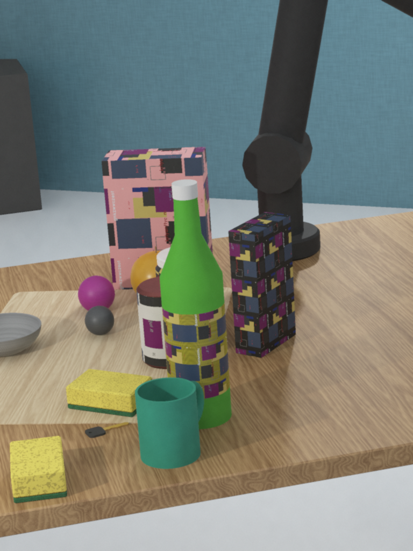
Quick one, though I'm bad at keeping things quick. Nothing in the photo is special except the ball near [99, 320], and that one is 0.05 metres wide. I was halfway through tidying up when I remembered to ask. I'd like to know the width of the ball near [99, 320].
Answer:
0.05 metres
